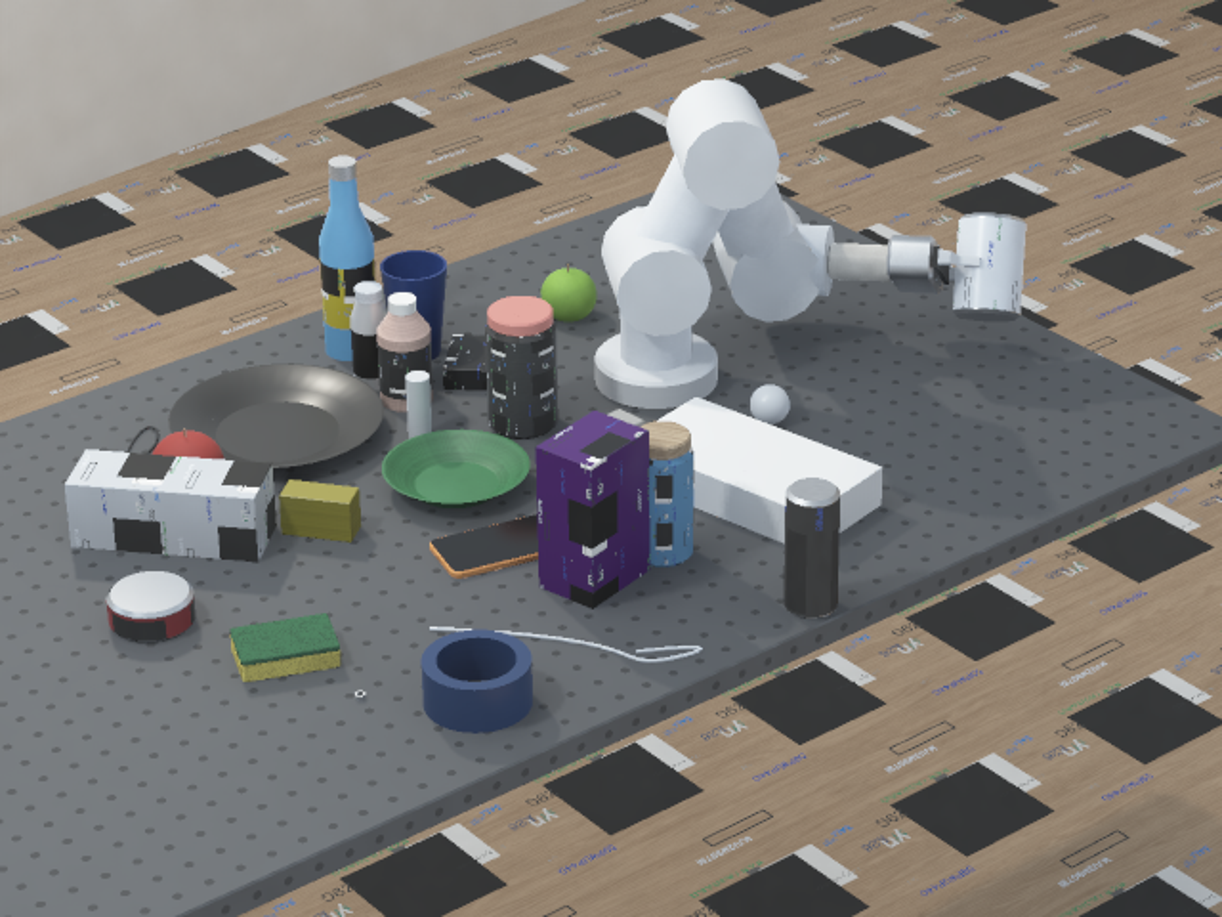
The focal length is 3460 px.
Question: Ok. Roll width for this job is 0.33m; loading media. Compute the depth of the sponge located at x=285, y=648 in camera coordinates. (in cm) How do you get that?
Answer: Real size ~ 9.8 cm
Edge pixels: (234, 655), (336, 639)
Apparent size = sqrt((336 - 234)**2 + (655 - 639)**2) = 103 px
Distance = focal length * real size / apparent size = 3460 * 9.8 / 103 = 329.2 cm
